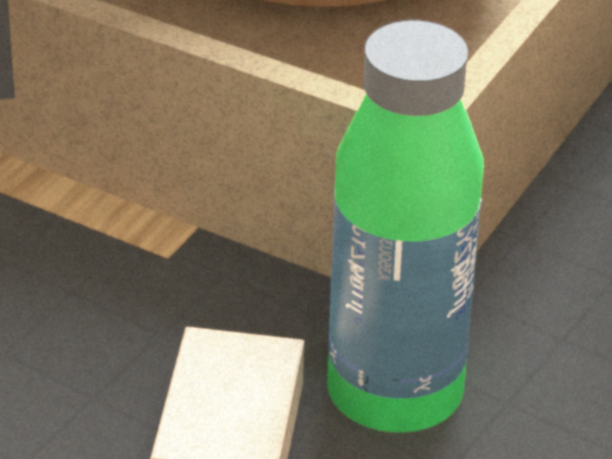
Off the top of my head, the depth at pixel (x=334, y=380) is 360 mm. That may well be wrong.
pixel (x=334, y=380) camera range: 774 mm.
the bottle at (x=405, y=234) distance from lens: 718 mm.
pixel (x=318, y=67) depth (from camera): 919 mm.
